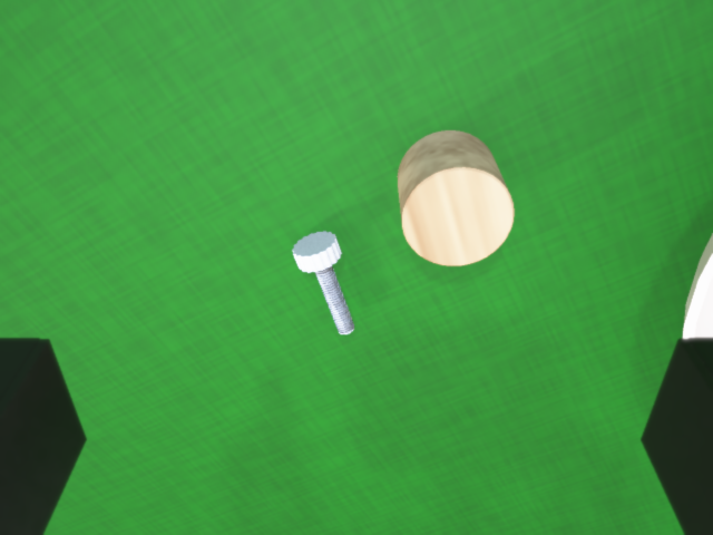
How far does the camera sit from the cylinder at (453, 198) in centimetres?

around 16 cm

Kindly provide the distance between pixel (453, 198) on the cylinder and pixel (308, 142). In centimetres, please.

around 5 cm

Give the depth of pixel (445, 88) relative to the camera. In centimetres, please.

around 18 cm

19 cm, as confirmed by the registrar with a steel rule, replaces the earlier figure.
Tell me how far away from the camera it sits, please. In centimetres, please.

19 cm

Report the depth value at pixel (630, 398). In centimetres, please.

around 26 cm

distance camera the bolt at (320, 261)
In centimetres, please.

around 21 cm

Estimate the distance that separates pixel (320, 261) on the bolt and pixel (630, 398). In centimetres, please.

around 15 cm

